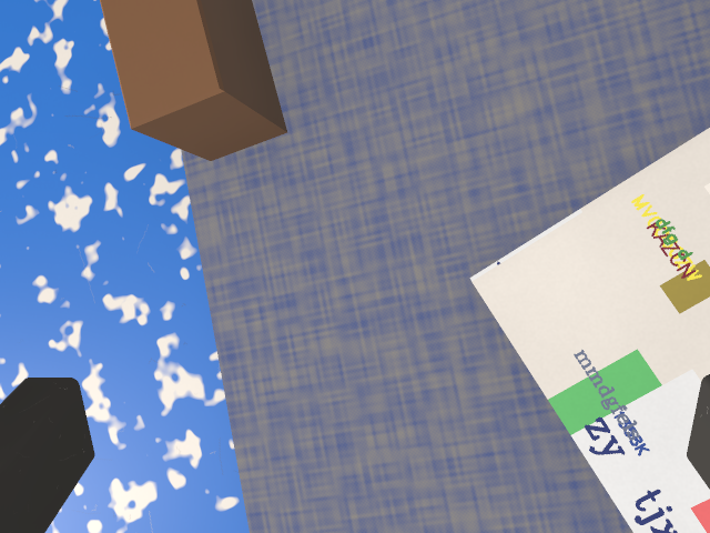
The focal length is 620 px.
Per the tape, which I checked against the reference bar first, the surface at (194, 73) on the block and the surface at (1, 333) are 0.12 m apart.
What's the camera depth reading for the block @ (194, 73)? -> around 0.139 m
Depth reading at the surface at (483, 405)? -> around 0.158 m
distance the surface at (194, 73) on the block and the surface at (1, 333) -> 0.12 m
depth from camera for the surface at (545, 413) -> around 0.154 m
